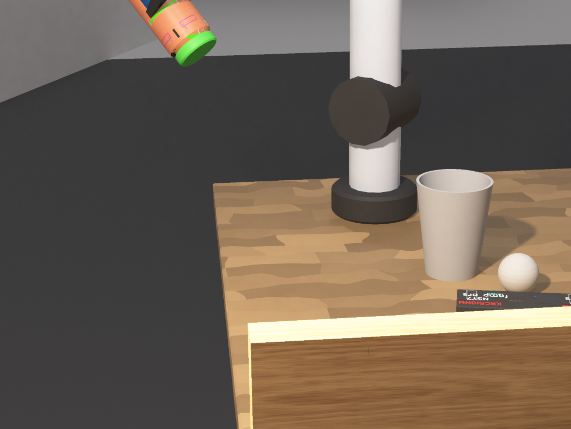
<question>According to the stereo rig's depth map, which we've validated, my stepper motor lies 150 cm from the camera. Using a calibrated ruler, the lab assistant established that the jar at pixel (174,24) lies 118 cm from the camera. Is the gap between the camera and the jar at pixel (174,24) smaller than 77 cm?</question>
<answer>Nope.</answer>
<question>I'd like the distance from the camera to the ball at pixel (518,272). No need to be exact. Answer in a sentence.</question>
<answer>The distance from the camera to the ball at pixel (518,272) is 94 cm.</answer>
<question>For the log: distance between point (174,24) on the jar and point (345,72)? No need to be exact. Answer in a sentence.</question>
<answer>Between point (174,24) on the jar and point (345,72), the distance is 284 cm.</answer>
